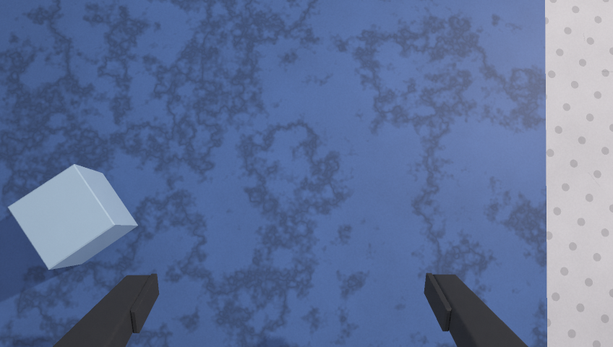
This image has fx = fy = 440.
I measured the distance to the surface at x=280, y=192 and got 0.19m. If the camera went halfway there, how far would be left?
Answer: 0.095m
